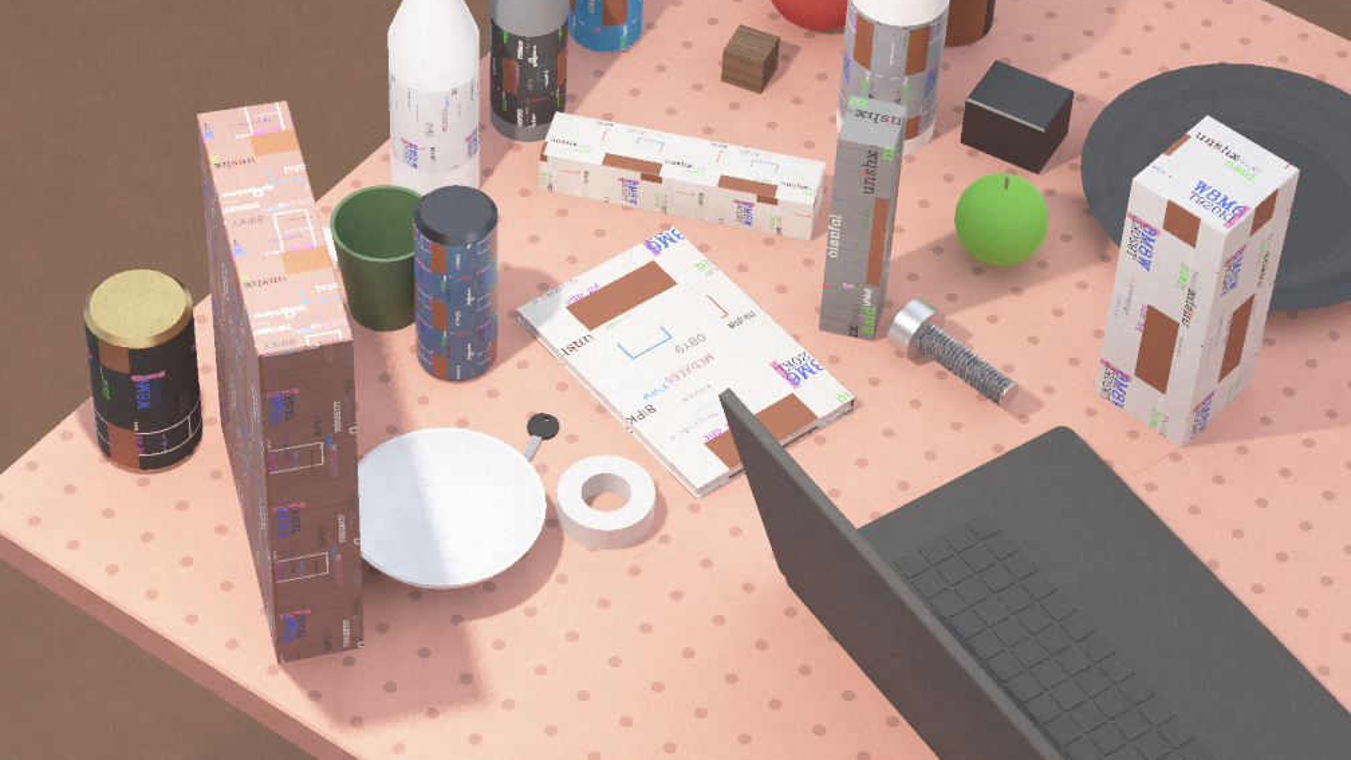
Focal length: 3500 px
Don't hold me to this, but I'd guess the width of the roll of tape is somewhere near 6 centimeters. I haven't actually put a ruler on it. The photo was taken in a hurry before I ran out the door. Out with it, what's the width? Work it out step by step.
Distance ≈ 218.7 cm
Endpoints: (556, 502), (653, 502)
Span in pixels = 653 − 556 = 97 px
Physical span = distance × span in pixels / focal length = 218.7 × 97 / 3500 = 6.1 cm
